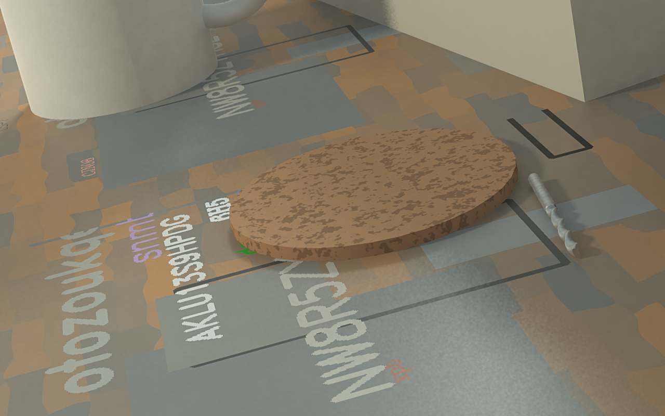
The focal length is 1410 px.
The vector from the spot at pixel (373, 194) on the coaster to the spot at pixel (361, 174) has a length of 1.8 cm.
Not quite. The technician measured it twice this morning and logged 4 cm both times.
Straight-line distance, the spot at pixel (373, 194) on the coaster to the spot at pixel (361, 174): 4 cm.
